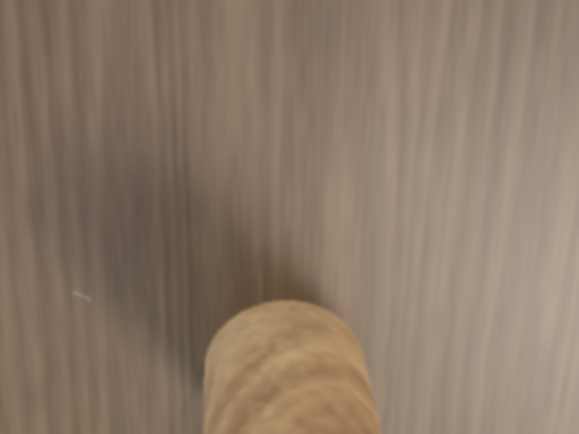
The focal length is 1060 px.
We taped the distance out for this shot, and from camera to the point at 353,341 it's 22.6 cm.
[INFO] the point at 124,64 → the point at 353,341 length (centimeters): 7.6
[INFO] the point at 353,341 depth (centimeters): 22.6
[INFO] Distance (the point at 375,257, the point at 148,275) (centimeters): 4.8
